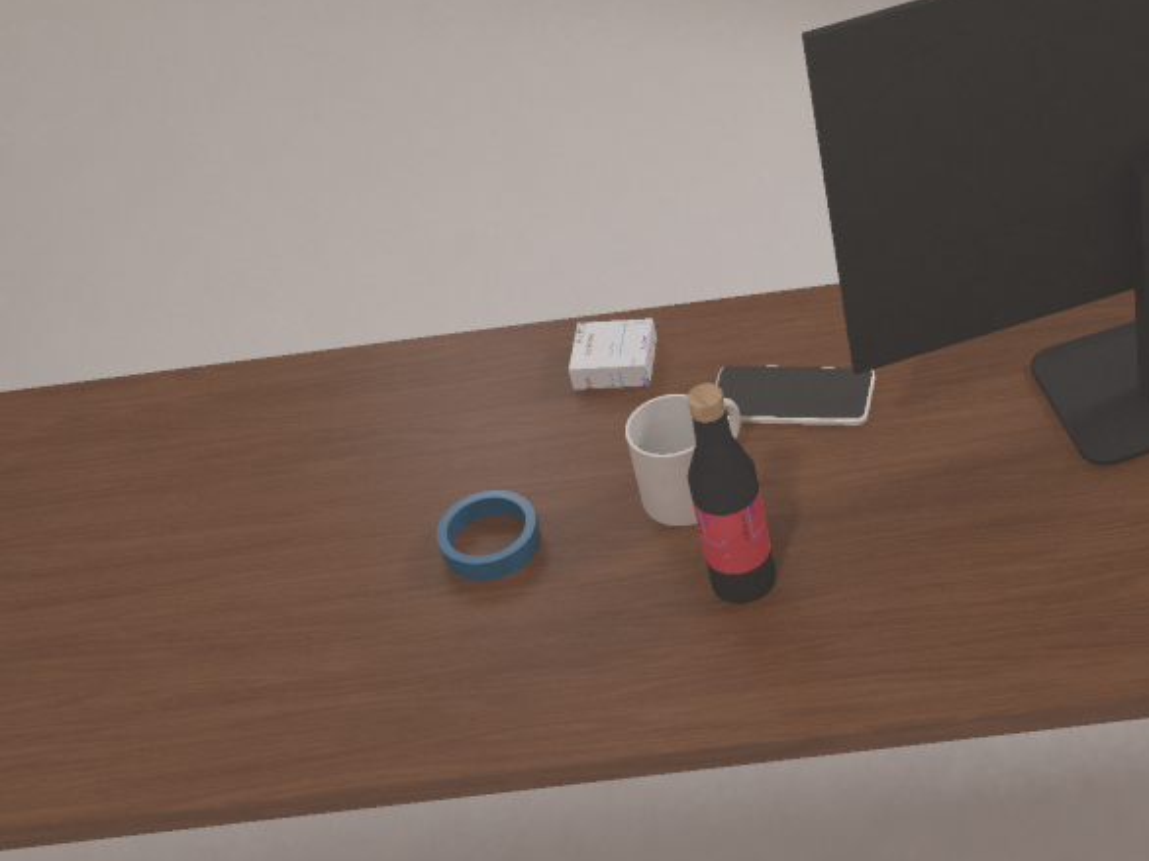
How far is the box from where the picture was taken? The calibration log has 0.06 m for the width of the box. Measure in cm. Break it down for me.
Actual size = 6.0 cm (your figure)
Edge pixels: (570, 356), (654, 351)
Apparent size = √((654 - 570)² + (356 - 351)²) = 84 px
Focal length ≈ 2320 px
Distance = focal length · actual size / apparent size = 2320 · 6.0 / 84 = 165.7 cm
